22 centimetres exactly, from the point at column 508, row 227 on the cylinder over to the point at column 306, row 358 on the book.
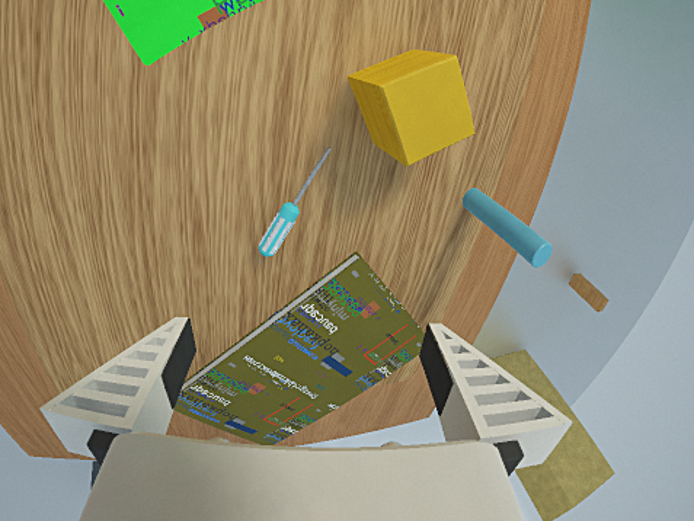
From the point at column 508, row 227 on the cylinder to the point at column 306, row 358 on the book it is 22 centimetres.
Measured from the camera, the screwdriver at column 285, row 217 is 24 centimetres away.
